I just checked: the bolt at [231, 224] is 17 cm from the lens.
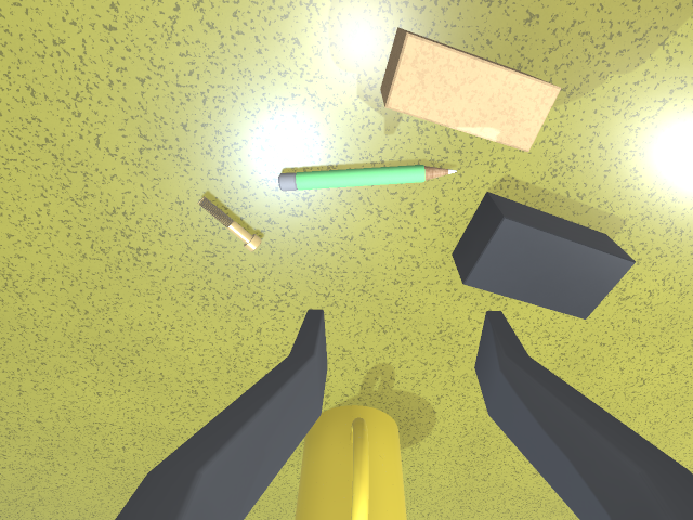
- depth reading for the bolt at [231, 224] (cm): 17
